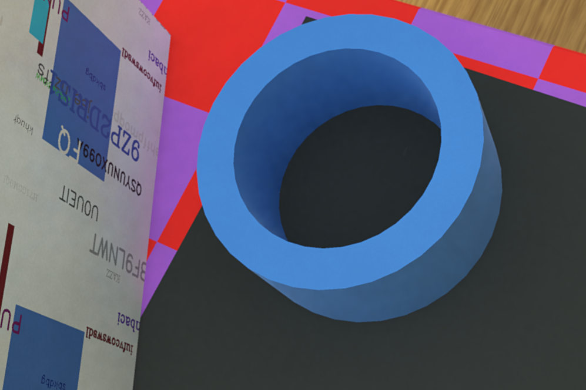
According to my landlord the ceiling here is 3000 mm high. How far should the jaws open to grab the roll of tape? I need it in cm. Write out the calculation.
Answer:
Depth ≈ 34.5 cm
Edges: (236, 70), (477, 259)
Apparent size = √((477 − 236)² + (259 − 70)²) = 306 px
Focal length ≈ 930 px
True size = depth × apparent size / focal length = 34.5 × 306 / 930 = 11.4 cm
